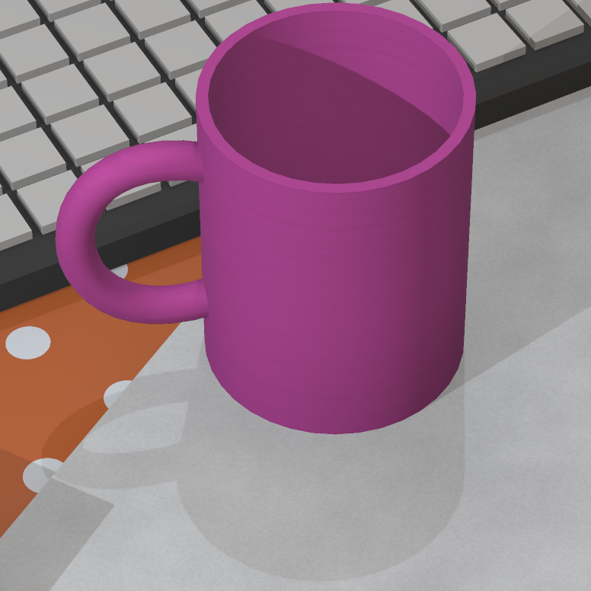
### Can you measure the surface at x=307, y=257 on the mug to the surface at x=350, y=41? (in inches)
2.6 inches

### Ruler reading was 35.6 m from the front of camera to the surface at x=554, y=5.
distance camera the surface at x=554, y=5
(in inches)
That 35.6 m doesn't fit this picture. I'd estimate 35.6 inches.

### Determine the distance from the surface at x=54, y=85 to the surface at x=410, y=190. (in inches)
6.3 inches

